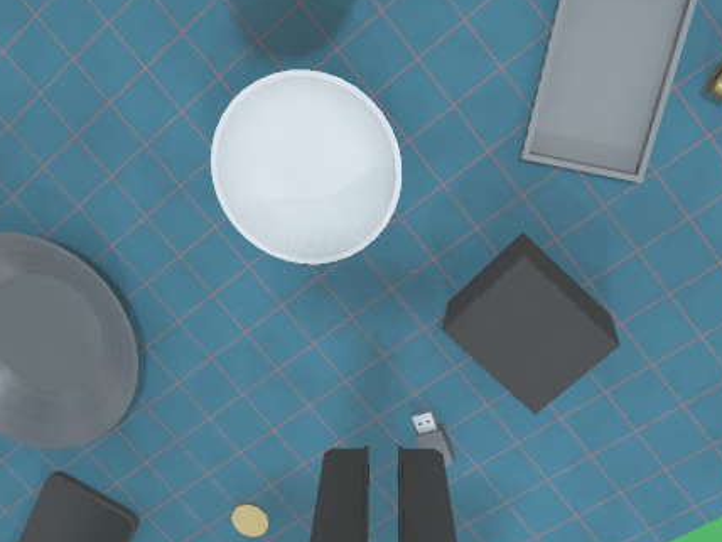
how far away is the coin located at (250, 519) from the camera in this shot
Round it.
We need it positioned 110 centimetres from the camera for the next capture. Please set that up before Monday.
52 centimetres
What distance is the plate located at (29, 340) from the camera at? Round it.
50 centimetres
